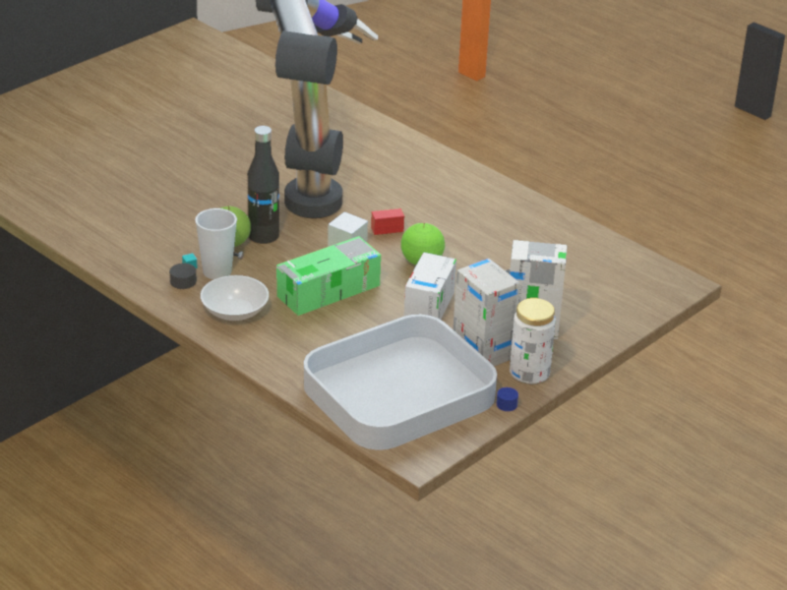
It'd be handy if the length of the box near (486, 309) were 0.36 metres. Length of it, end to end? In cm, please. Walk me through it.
Distance from the camera ≈ 318.8 cm
Opposite edges: (482, 355), (489, 259)
Span in the image = √((489 - 482)² + (355 - 259)²) = 96 px
Focal length ≈ 1850 px
True span = distance from the camera · span in the image / focal length = 318.8 · 96 / 1850 = 16.5 cm
